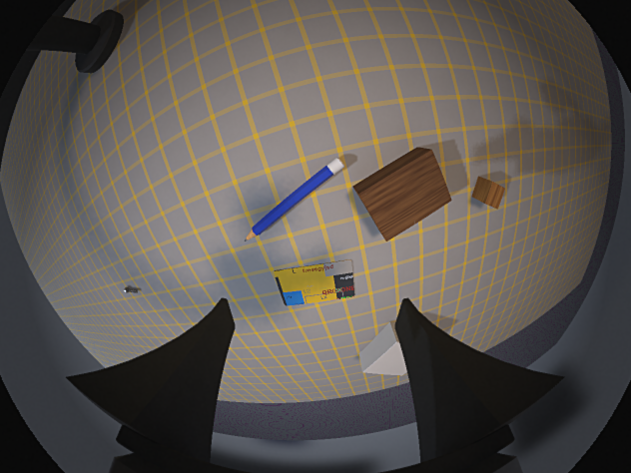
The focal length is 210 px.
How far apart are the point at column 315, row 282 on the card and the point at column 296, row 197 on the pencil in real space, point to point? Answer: 102 millimeters
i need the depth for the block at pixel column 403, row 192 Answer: 164 millimeters
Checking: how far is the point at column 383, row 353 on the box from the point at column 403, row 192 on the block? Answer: 213 millimeters
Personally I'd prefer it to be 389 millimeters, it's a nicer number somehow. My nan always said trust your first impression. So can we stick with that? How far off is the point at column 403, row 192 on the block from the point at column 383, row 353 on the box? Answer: 213 millimeters
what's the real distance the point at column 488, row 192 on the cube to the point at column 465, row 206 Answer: 35 millimeters
